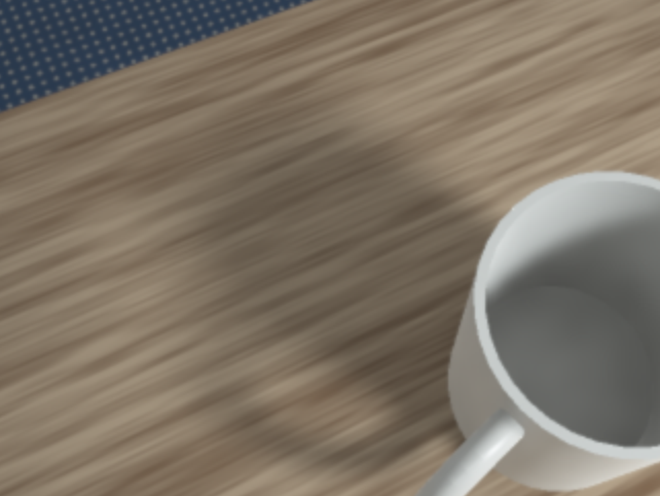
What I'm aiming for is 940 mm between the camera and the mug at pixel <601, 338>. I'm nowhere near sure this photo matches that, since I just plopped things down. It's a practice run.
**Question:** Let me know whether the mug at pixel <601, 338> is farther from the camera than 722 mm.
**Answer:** no

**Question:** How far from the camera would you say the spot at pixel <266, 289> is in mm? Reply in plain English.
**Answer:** The distance between the lens and the spot at pixel <266, 289> is 292 mm.

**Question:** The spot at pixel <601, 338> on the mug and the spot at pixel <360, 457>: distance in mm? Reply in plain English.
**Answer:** In the real scene, the spot at pixel <601, 338> on the mug and the spot at pixel <360, 457> are separated by 103 mm, point to point.

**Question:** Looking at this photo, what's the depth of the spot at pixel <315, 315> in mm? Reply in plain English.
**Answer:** In camera coordinates, the spot at pixel <315, 315> has a depth of 286 mm.

